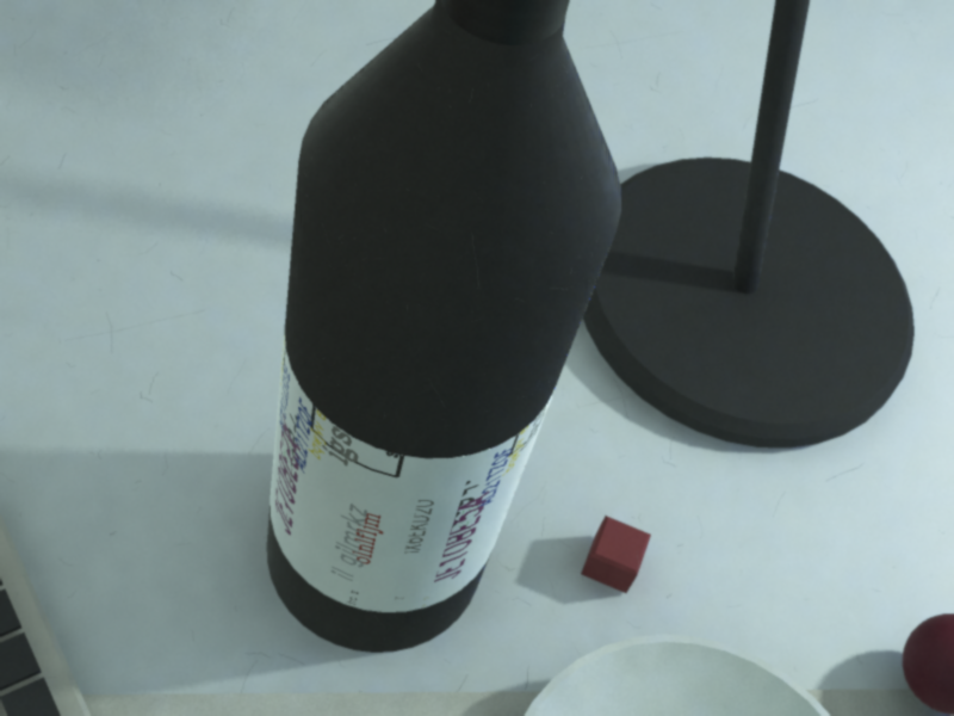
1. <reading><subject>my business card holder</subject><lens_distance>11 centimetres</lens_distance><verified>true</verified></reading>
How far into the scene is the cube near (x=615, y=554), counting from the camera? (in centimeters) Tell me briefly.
About 56 centimetres.
